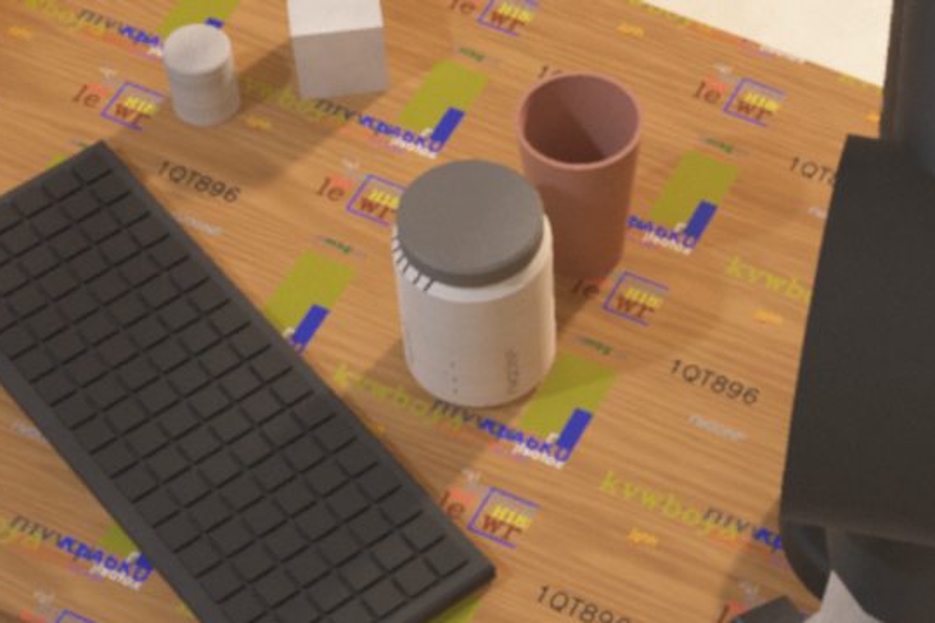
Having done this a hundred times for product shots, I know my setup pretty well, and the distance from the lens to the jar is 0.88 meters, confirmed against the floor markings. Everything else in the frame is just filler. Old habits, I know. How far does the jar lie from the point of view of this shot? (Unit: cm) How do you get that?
Distance ≈ 88.0 cm (given)
So the depth is 88.0 cm.
